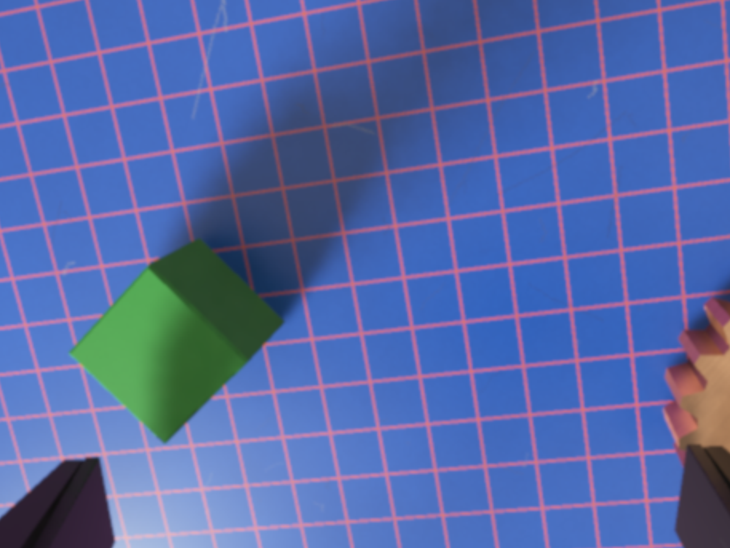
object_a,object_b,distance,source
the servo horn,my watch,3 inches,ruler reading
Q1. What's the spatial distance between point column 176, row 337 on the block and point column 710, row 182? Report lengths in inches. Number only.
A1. 3.7

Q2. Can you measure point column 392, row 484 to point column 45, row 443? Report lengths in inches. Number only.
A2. 2.9

